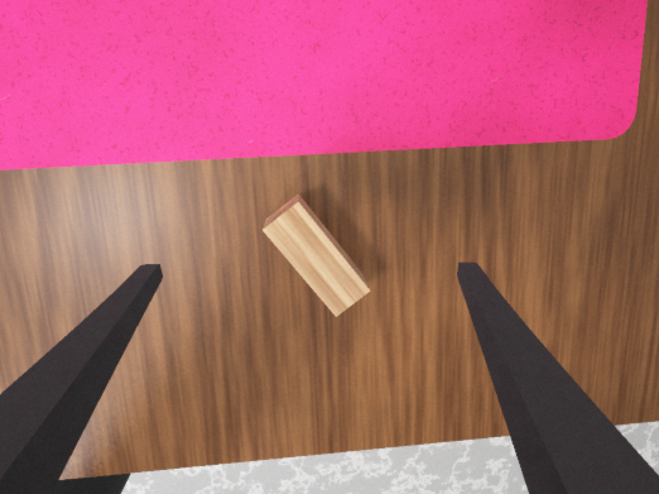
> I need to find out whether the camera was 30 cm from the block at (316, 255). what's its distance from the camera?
23.7 cm
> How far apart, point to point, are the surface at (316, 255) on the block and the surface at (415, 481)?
123 cm
